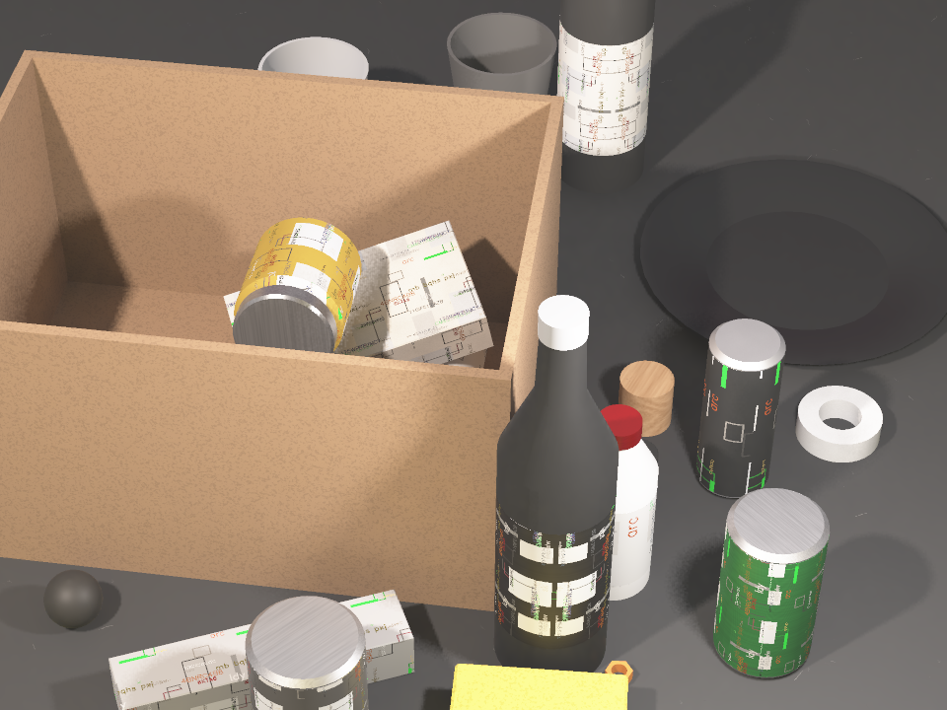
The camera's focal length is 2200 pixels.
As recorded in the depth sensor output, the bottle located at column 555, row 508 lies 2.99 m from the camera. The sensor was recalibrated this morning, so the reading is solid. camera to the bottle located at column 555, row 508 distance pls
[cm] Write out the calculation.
Depth = 299.0 cm (as stated)
There's nothing to calculate: the depth is 299.0 cm.
